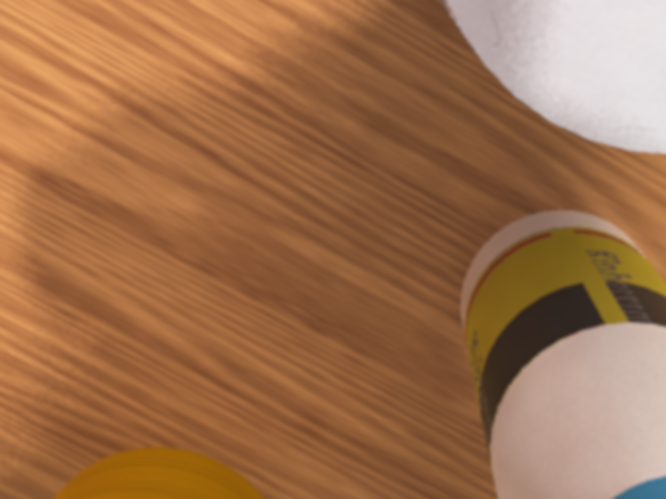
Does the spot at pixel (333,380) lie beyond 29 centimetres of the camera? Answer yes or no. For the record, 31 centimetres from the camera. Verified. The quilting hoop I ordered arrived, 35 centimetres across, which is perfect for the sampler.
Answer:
Yes.
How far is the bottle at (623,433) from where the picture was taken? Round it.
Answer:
Depth: 19 centimetres.
